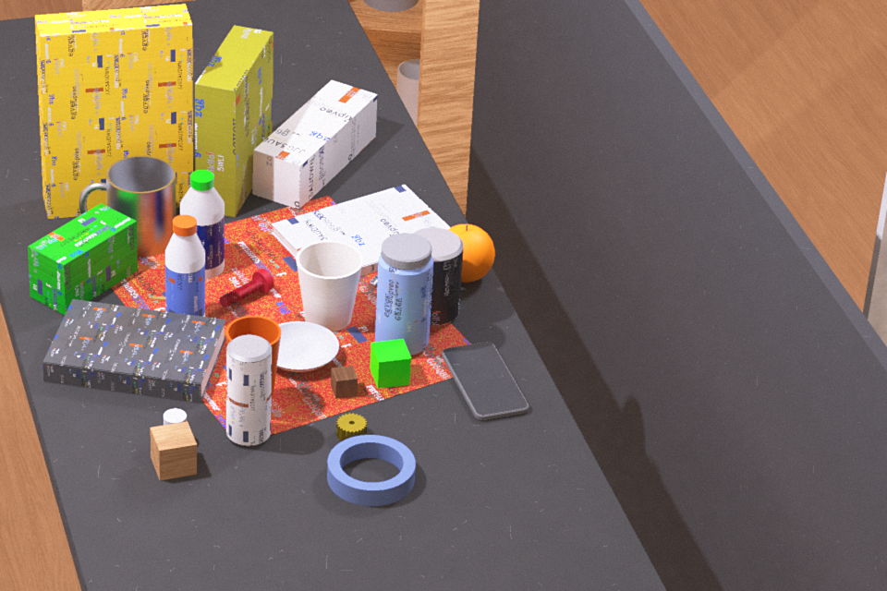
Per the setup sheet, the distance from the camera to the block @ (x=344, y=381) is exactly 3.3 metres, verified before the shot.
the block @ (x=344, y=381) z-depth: 3.3 metres.
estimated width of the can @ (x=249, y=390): 0.05 metres.
